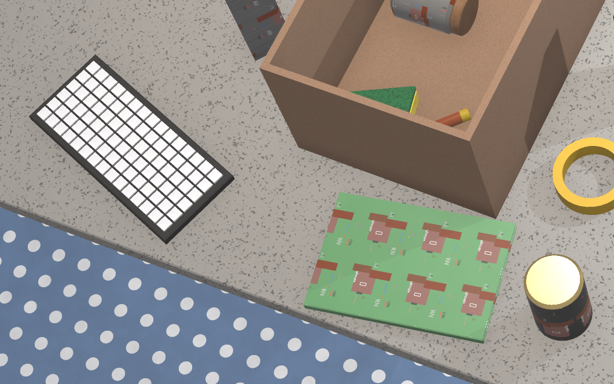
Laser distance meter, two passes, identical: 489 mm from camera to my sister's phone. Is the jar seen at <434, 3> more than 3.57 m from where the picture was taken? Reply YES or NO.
NO
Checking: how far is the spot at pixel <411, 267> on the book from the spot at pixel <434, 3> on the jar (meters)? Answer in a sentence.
The straight-line distance between the spot at pixel <411, 267> on the book and the spot at pixel <434, 3> on the jar is 0.37 m.
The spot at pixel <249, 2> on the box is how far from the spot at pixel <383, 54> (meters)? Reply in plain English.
Straight-line distance, the spot at pixel <249, 2> on the box to the spot at pixel <383, 54>: 0.21 m.
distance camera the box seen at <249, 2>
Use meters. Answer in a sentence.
In camera coordinates, the box seen at <249, 2> has a depth of 2.86 m.
